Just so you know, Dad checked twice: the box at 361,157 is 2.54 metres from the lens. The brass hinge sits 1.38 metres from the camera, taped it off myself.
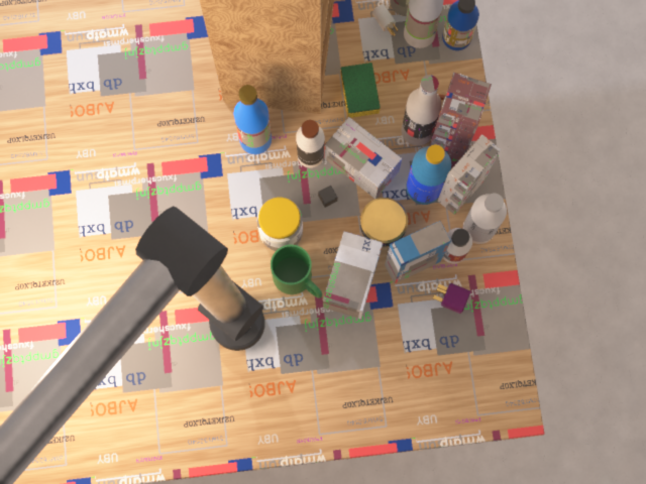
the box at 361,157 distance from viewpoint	2.54 metres
